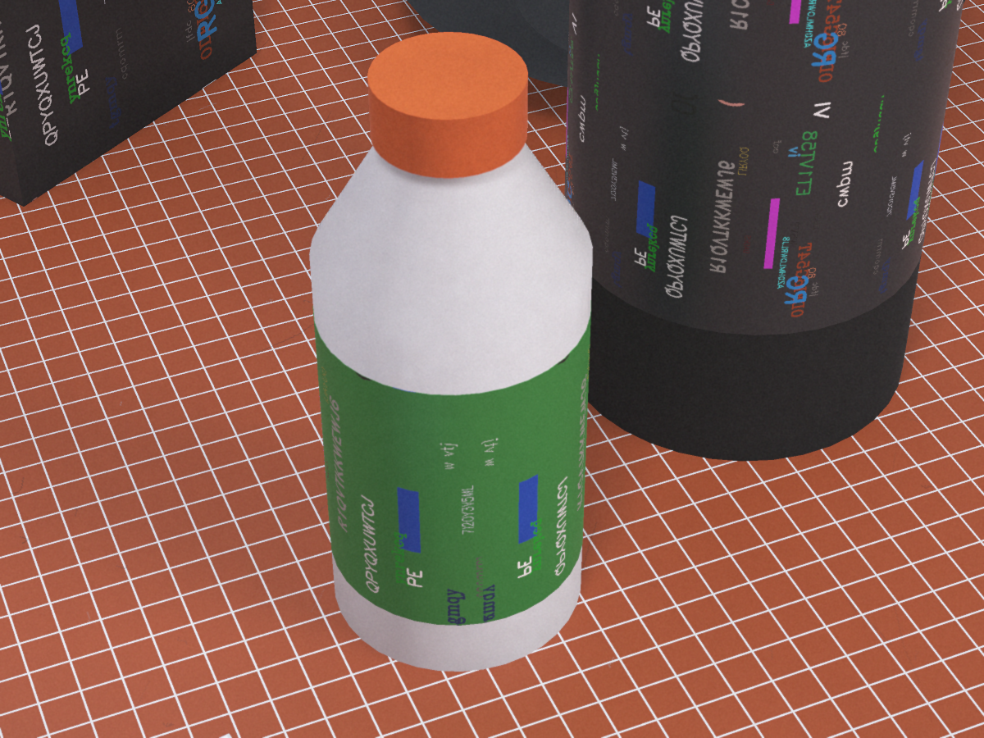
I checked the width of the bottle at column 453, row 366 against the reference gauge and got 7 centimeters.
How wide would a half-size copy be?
3.5 centimeters.

